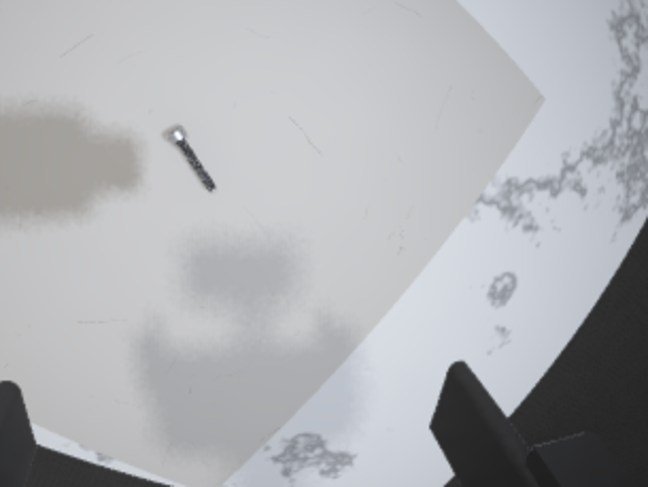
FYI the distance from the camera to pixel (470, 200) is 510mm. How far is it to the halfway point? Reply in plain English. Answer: That would be 255mm.
